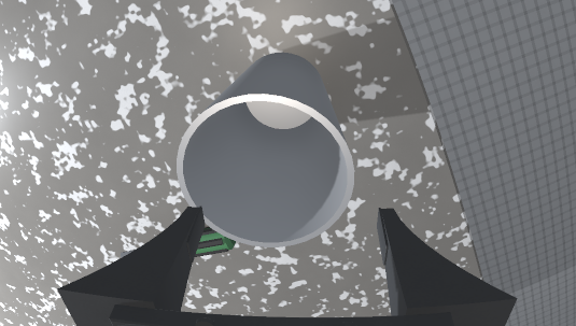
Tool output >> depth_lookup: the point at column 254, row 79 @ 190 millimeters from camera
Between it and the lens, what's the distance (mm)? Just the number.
190

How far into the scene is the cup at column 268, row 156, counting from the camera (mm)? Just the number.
255

